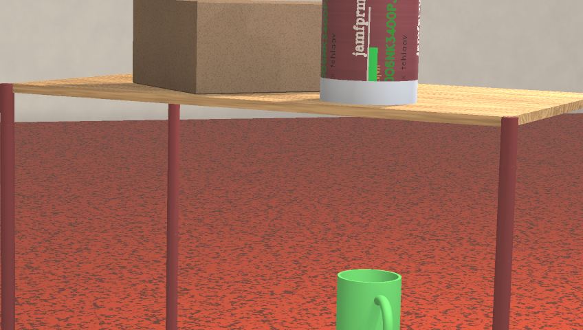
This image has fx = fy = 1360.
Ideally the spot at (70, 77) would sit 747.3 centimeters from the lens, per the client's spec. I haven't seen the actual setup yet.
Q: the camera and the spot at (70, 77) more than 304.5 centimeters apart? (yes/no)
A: Yes
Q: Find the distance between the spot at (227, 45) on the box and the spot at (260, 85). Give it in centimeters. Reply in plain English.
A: About 3.8 centimeters, straight-line.
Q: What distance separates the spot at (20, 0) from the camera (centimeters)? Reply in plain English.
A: Maybe 366.3 centimeters.
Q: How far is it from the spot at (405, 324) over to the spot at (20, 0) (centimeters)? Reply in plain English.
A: The distance is about 234.7 centimeters.
